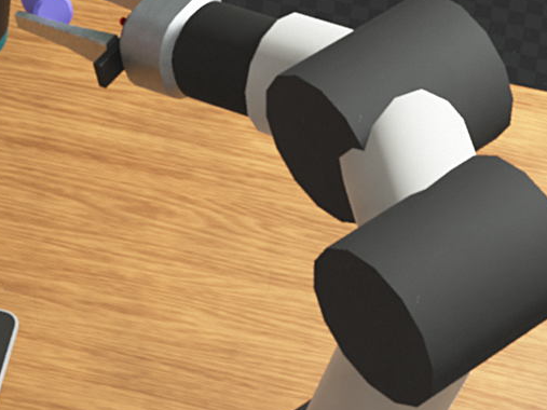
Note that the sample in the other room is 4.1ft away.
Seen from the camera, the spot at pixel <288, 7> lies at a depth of 10ft.
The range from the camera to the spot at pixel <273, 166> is 6ft.
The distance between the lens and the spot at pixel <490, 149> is 6ft.
